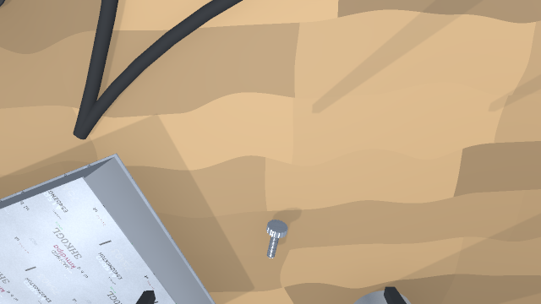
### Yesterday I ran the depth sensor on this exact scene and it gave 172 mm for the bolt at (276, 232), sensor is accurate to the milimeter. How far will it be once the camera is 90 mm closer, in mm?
82 mm

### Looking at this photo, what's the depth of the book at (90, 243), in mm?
150 mm

